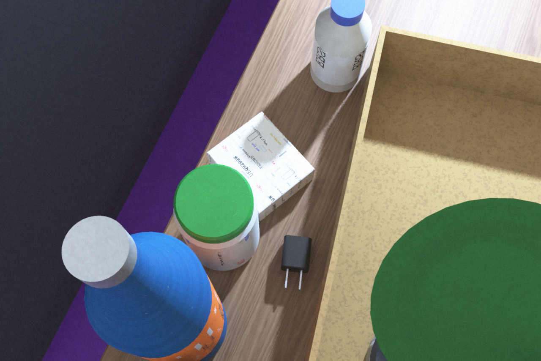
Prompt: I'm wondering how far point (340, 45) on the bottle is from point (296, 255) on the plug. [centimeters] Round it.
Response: Roughly 20 centimetres.

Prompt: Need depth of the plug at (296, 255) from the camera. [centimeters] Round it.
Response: Roughly 55 centimetres.

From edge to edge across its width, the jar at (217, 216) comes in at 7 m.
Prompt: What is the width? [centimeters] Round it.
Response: Roughly 7 centimetres. The 7 m figure must have the wrong number or unit.

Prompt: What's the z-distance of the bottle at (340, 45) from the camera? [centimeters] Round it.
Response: Roughly 56 centimetres.

